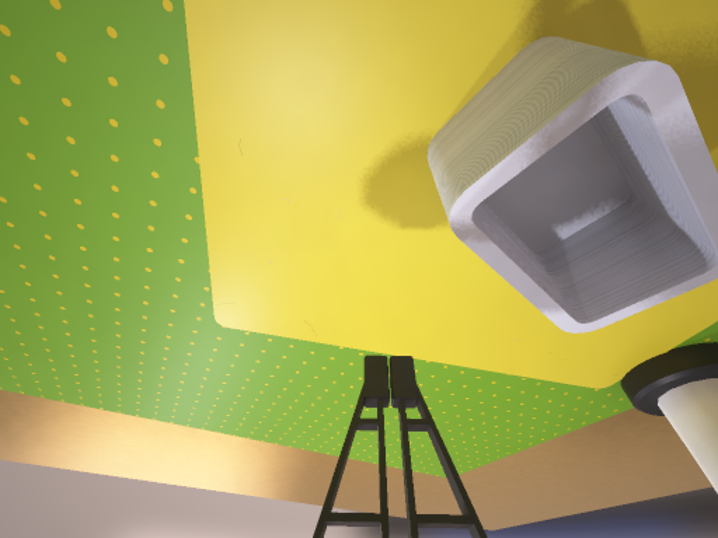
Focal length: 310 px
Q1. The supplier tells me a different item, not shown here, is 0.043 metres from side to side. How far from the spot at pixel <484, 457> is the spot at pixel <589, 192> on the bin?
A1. 0.414 metres

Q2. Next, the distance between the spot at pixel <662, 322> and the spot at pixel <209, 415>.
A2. 0.44 metres

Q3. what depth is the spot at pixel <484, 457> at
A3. 0.433 metres

